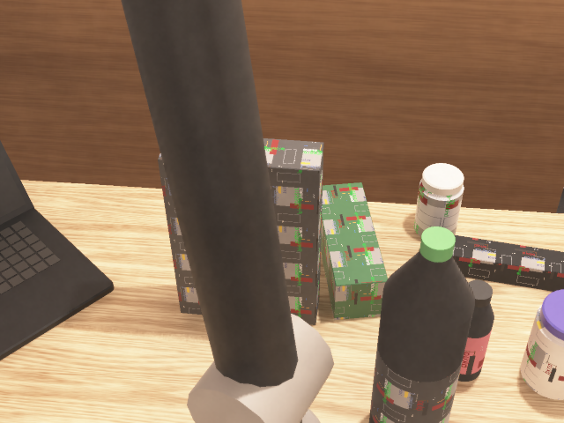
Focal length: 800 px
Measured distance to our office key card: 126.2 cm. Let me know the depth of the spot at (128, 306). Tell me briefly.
107.4 cm from the camera.
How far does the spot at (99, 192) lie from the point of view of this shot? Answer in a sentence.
It's about 124.7 cm away.
